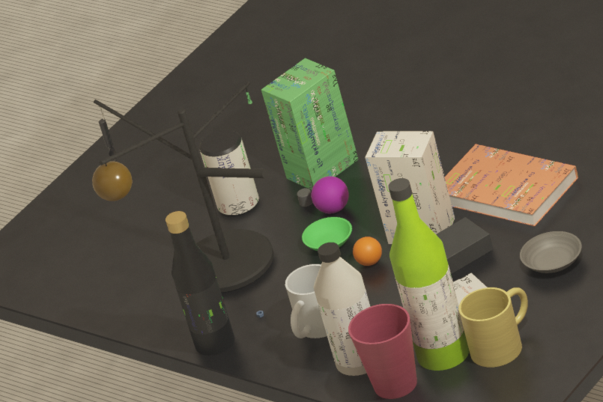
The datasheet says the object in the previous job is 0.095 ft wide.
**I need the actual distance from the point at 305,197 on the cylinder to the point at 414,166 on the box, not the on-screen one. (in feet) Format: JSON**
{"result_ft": 0.9}

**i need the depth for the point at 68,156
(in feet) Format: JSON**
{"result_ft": 21.6}

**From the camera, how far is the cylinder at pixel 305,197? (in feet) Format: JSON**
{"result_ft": 16.4}

